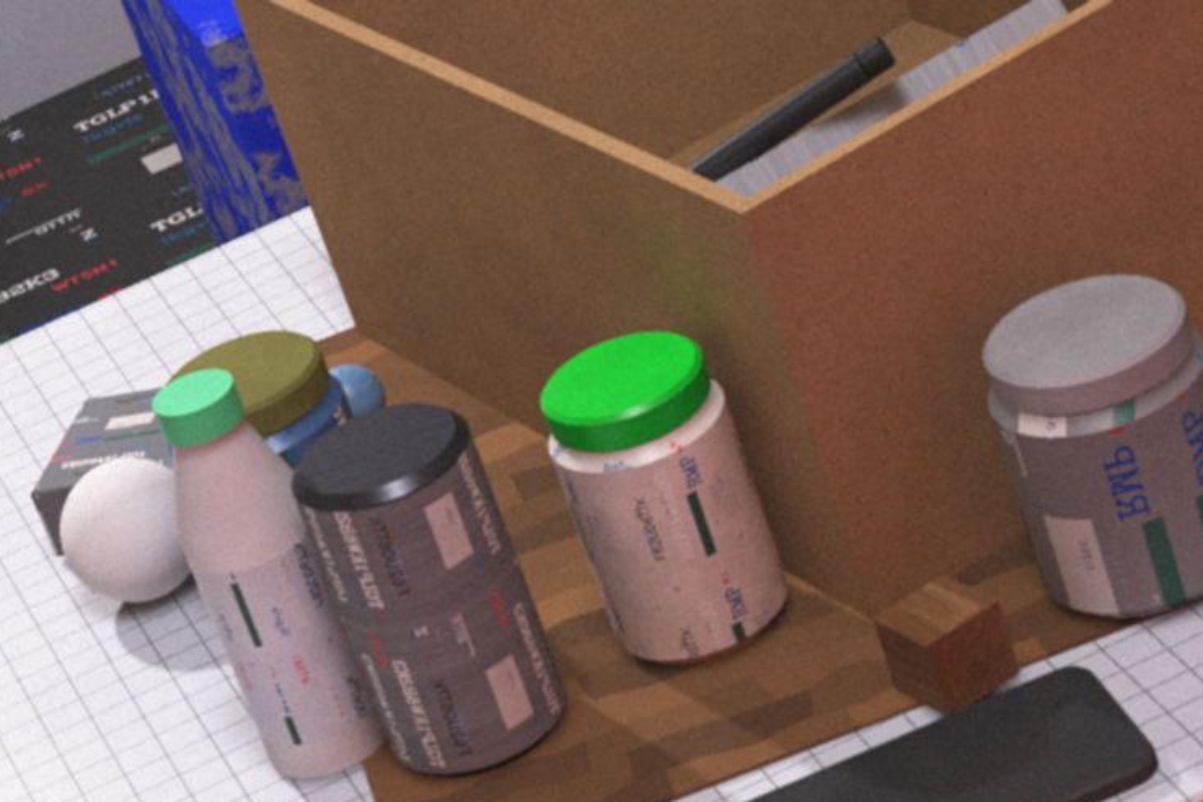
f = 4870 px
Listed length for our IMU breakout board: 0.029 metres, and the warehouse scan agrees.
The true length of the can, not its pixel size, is 0.13 metres.
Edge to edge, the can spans 0.06 metres.
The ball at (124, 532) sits 1.89 metres from the camera.
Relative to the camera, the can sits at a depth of 1.69 metres.
